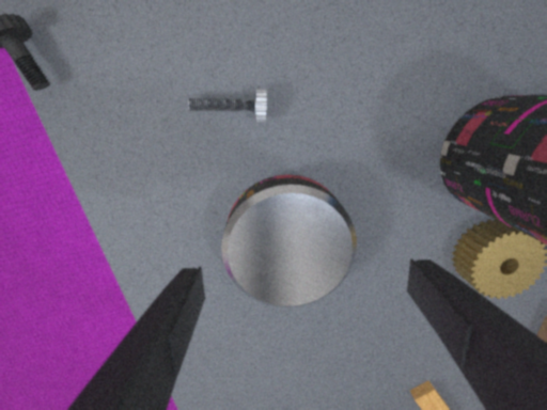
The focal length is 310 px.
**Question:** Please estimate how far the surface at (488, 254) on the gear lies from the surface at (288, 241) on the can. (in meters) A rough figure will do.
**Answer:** 0.14 m

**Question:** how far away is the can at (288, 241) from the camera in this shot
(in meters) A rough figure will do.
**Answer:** 0.19 m

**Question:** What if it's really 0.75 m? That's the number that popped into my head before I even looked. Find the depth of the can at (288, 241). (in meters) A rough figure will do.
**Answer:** 0.19 m

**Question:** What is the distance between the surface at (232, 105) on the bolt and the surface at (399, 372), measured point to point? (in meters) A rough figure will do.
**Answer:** 0.26 m

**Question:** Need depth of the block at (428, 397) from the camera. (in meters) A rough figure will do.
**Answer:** 0.27 m

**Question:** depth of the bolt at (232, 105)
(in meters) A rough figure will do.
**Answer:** 0.18 m

